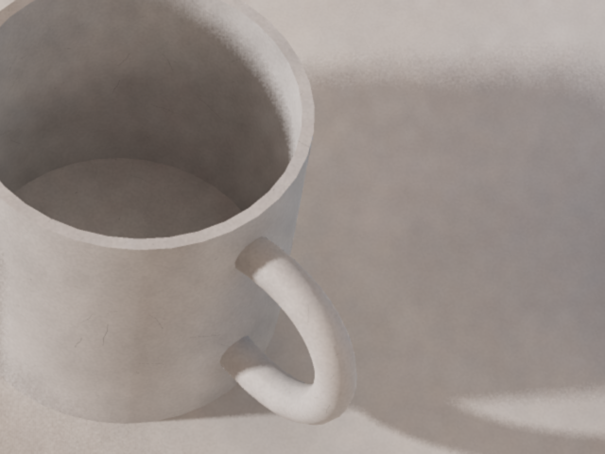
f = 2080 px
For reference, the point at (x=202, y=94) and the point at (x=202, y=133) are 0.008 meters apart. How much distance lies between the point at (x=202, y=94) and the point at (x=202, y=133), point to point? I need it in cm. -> 0.8 cm.
